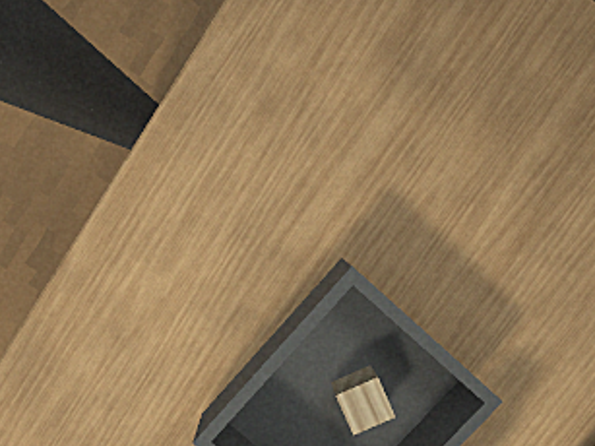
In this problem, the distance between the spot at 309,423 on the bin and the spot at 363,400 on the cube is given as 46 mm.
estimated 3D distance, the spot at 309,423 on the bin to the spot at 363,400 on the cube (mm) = 46
